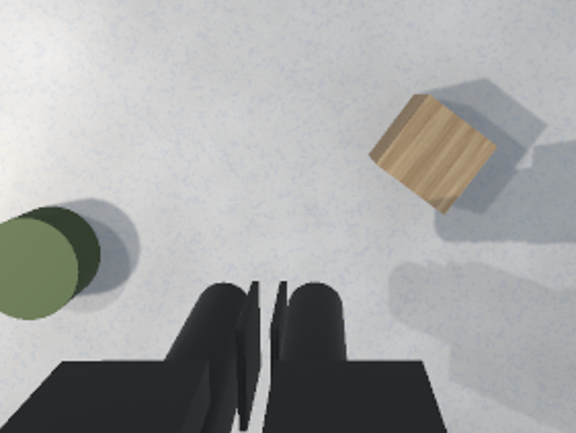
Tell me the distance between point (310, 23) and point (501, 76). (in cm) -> About 7.3 cm.
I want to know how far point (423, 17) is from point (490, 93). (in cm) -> About 3.8 cm.
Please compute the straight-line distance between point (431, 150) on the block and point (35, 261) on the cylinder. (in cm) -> About 14 cm.
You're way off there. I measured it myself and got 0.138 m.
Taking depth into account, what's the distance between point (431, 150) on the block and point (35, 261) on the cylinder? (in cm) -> 13.8 cm.
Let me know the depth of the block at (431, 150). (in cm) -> About 17.8 cm.
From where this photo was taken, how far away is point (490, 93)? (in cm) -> About 20 cm.
